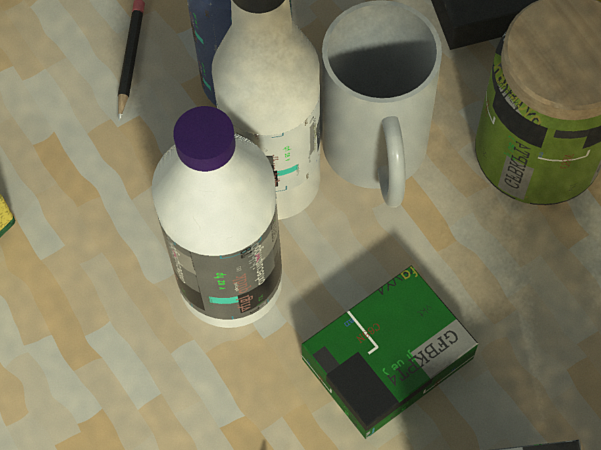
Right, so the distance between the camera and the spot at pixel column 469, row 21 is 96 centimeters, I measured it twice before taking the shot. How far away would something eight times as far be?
768 centimeters

